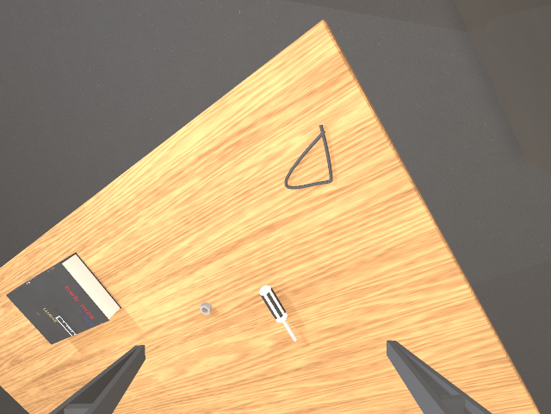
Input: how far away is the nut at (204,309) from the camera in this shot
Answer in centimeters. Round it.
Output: 52
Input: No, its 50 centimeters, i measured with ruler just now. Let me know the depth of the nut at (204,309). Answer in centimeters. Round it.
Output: 50
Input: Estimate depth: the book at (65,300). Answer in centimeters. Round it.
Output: 53
